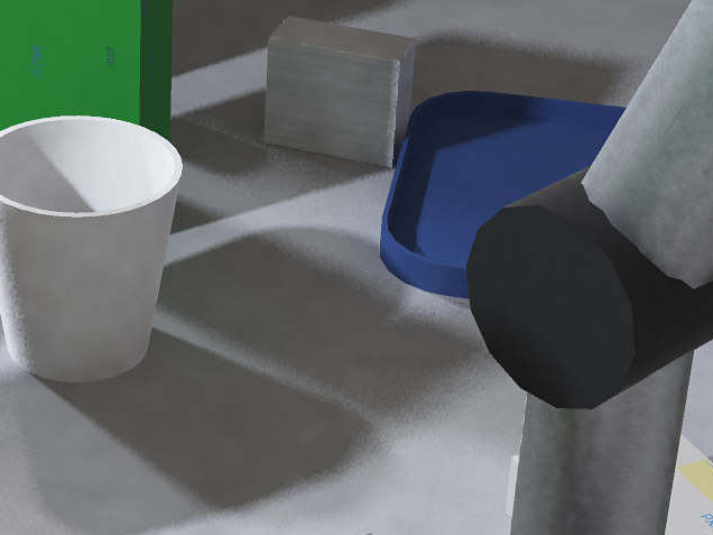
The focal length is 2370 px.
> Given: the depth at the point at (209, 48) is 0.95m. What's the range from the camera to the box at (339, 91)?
0.863m.
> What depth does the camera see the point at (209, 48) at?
0.95m.
